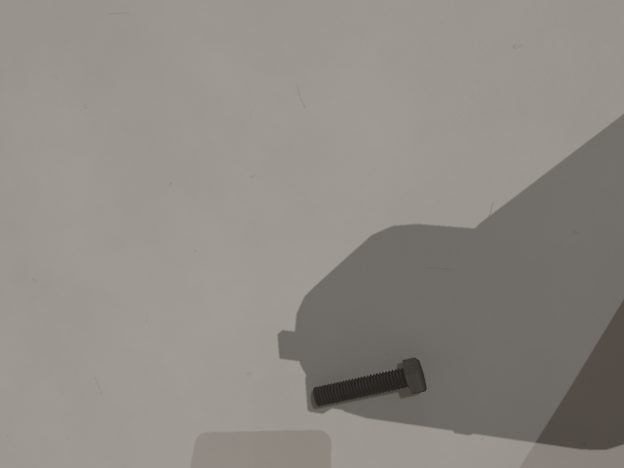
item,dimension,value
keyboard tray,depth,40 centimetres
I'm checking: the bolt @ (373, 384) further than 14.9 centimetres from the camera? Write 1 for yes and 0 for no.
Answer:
1
